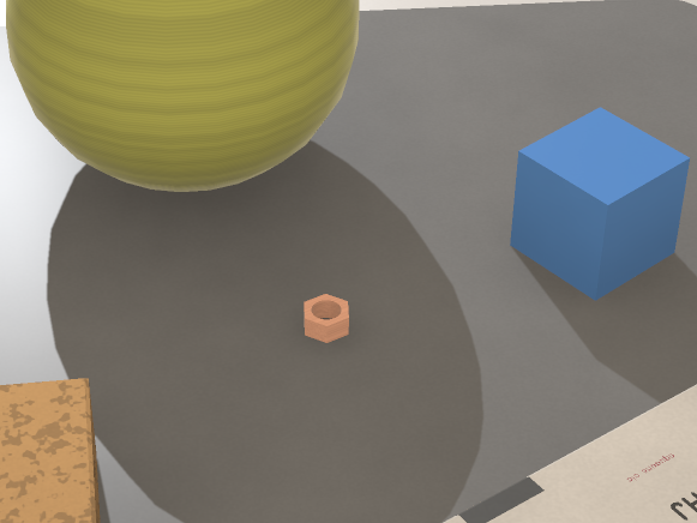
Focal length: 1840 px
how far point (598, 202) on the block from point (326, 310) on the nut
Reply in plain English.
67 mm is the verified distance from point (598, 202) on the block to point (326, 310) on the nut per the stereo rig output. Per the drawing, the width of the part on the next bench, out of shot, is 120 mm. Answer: Straight line: 67 mm.
